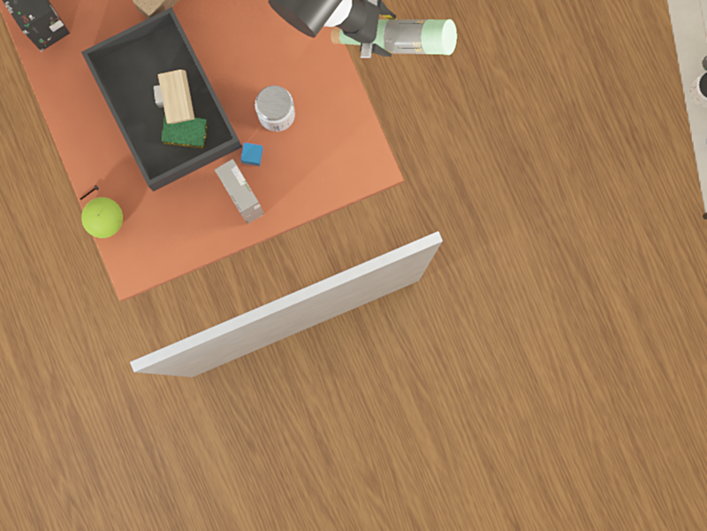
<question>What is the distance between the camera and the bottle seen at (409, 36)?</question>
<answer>about 8 ft</answer>
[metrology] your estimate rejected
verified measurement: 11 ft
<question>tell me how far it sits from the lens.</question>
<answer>11 ft</answer>
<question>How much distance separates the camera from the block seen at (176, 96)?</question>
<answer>about 12.3 ft</answer>
